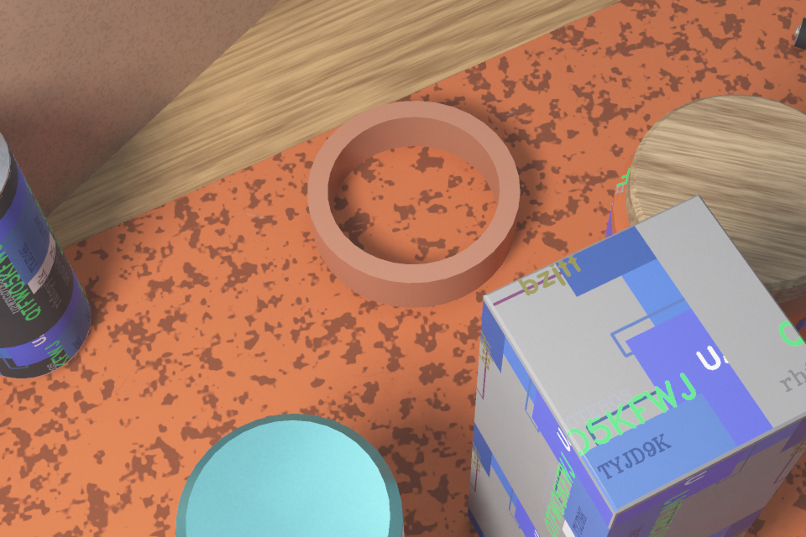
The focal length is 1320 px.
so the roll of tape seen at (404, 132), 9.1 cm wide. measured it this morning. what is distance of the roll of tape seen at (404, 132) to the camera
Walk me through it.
Actual span = 9.1 cm (given)
Opposite edges: (308, 204), (518, 204)
Span in the image = 518 - 308 = 210 px
Distance from the camera = focal length × actual span / span in the image = 1320 × 9.1 / 210 = 57.2 cm
